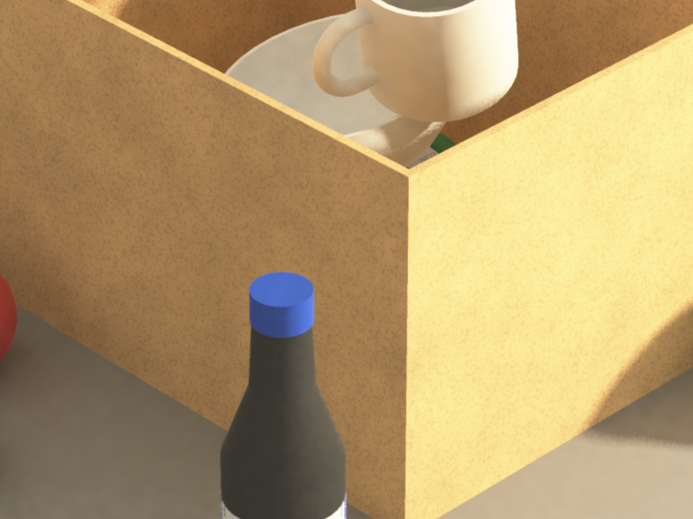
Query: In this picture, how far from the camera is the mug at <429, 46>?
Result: 6.7 ft.
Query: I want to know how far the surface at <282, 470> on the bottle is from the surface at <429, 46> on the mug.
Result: 1.1 ft.
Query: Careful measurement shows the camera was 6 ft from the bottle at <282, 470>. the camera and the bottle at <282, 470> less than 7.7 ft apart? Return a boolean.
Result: True
